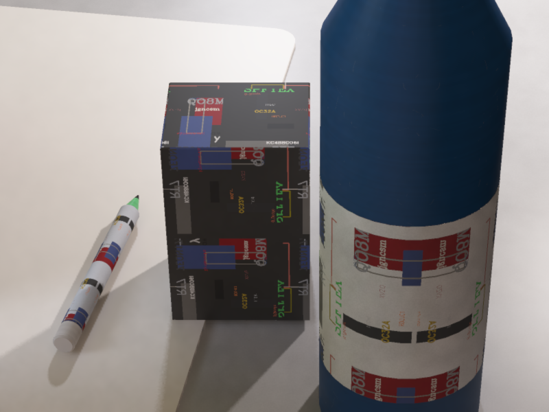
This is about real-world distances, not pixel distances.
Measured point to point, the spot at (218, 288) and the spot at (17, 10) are 394 mm apart.
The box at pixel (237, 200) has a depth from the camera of 854 mm.
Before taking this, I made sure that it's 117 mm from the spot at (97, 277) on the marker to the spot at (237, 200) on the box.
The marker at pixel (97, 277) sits 921 mm from the camera.
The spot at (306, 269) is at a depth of 882 mm.
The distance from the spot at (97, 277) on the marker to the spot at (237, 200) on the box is 117 mm.
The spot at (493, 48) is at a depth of 694 mm.
